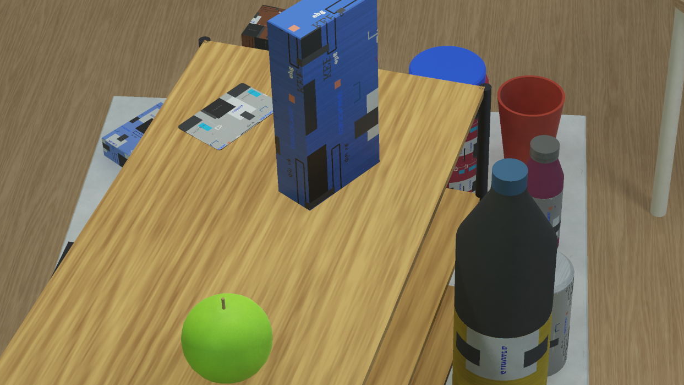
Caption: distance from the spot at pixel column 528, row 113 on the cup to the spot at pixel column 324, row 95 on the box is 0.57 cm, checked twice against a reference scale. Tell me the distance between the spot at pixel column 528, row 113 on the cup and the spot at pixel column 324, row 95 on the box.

I think there's been a mix-up: it looks like 0.57 m, not 0.57 cm.

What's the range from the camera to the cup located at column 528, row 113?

1.87 m from the camera.

